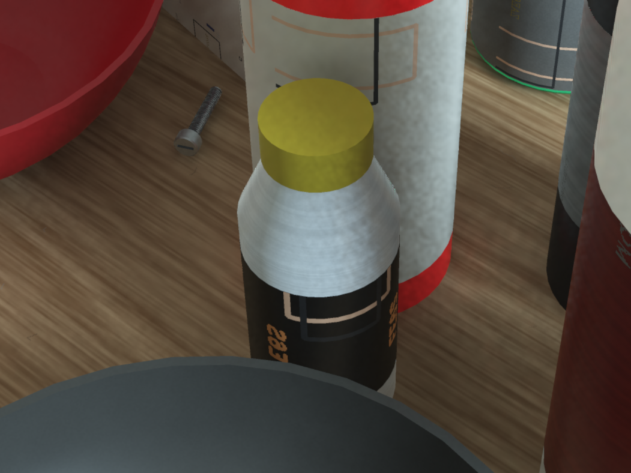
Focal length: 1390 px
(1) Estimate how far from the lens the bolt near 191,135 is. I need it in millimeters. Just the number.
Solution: 505
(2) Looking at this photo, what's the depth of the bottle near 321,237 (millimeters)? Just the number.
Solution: 363
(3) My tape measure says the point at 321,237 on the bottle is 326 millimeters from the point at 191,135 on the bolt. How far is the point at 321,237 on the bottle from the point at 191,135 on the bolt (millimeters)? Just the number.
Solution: 326
